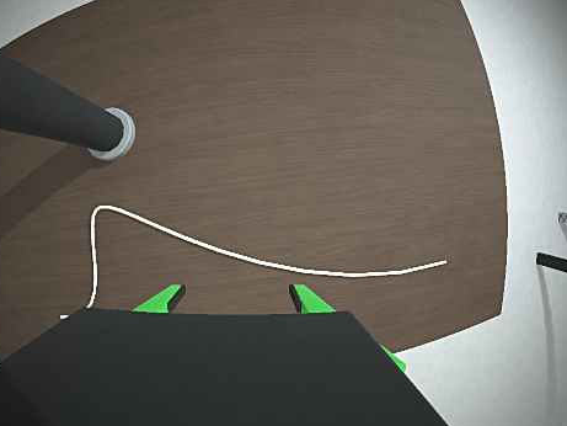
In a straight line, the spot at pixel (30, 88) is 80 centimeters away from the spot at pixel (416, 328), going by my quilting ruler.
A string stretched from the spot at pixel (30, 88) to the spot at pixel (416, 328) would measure 80 centimeters.
